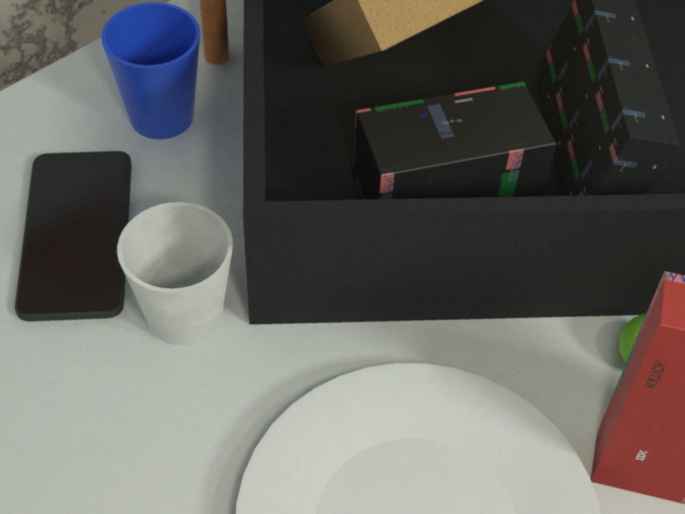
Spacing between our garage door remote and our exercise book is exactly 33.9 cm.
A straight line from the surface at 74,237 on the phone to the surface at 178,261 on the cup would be 9.1 cm long.
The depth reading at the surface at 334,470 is 74.8 cm.
